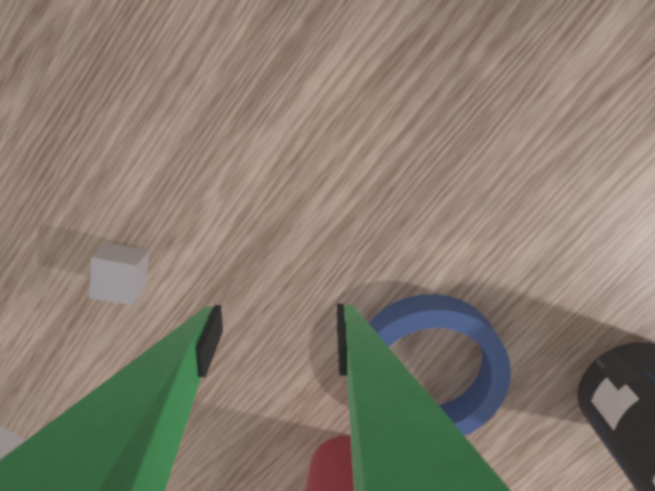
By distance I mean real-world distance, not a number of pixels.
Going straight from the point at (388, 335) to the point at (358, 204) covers 8.4 cm.
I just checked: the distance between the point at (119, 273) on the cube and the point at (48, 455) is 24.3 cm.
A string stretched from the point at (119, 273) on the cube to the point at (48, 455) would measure 24.3 cm.
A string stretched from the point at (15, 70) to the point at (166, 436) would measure 27 cm.
